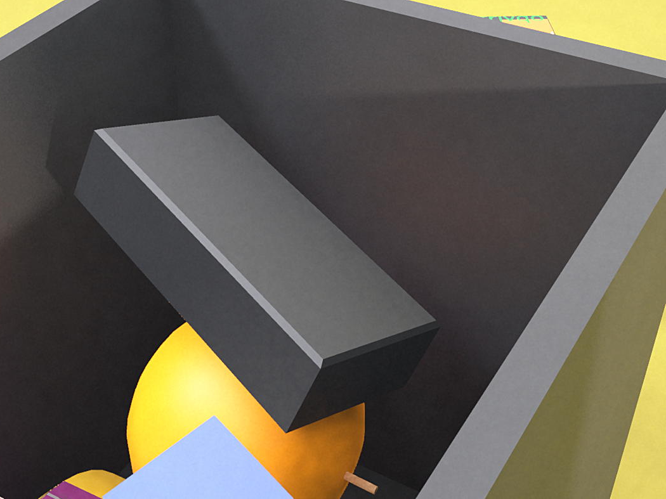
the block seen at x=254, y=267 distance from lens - 29.8 centimetres
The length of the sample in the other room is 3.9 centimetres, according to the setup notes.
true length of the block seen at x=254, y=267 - 11.3 centimetres
